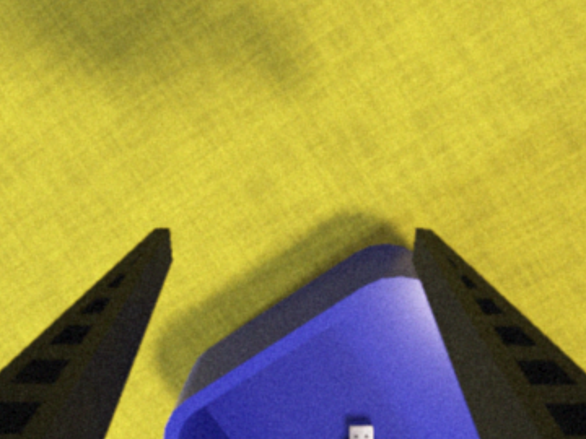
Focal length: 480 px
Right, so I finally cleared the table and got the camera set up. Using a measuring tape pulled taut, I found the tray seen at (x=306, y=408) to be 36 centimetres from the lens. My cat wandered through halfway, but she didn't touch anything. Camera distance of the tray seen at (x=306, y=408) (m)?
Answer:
Using the given value, 0.36m.
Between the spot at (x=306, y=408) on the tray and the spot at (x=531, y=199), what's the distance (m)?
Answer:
I get 0.211m.
